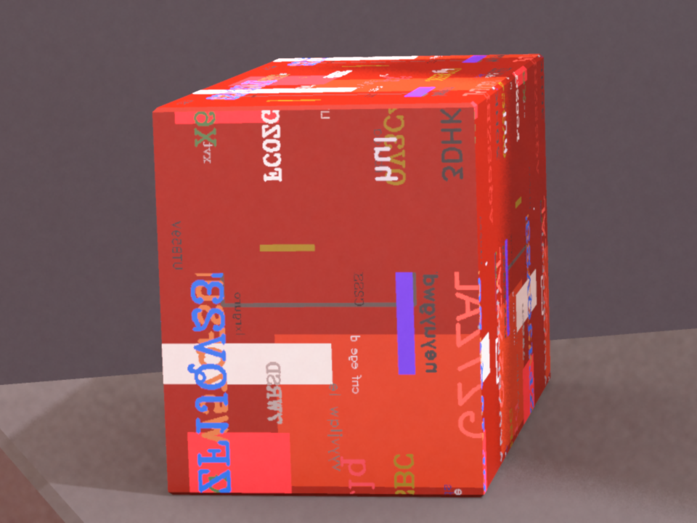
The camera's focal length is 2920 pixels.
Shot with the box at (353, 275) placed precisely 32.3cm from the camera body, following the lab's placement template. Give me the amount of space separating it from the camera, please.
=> It's 32.3cm away.
